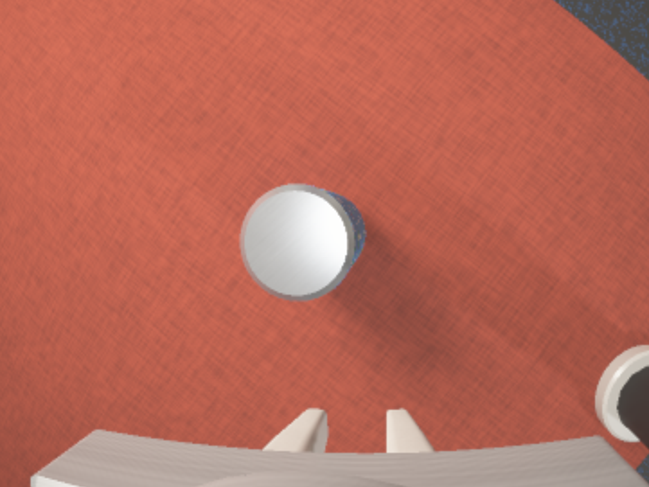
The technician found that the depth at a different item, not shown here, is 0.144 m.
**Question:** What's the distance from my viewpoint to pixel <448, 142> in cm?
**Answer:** 36.7

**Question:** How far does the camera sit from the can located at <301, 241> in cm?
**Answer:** 26.5

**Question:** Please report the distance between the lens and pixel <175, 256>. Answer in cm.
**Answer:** 40.5

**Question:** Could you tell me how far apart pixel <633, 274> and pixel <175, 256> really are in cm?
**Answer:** 39.7

